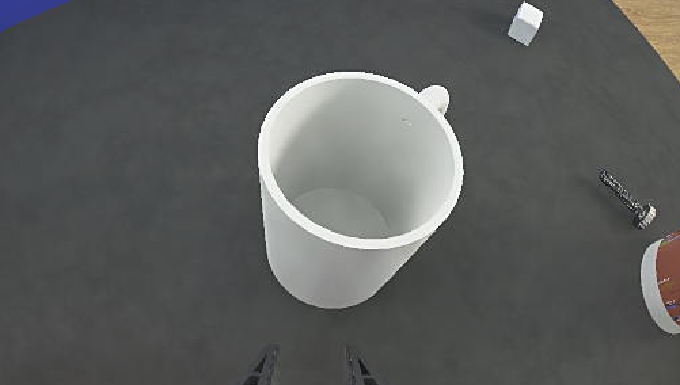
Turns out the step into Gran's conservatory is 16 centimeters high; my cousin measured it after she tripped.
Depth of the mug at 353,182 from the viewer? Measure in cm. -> 21 centimeters
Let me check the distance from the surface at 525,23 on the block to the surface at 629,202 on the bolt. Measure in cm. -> 15.7 centimeters
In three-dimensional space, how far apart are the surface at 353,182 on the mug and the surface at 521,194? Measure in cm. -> 11 centimeters
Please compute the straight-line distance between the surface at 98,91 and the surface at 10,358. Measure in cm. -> 17.4 centimeters
